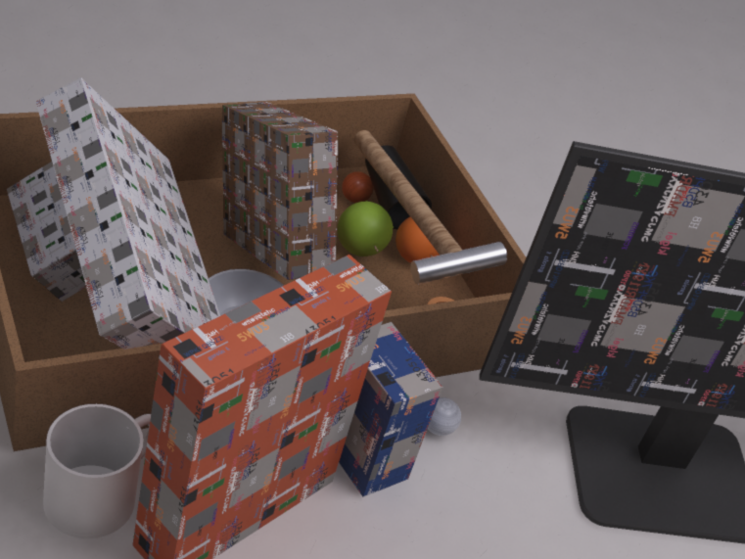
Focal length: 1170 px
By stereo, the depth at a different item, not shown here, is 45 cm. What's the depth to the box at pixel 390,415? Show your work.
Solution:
Real span ≈ 7.7 cm
Edge pixels: (356, 403), (427, 425)
Apparent span = √((427 - 356)² + (425 - 403)²) = 74 px
Distance = focal length · real span / apparent span = 1170 · 7.7 / 74 = 121.7 cm
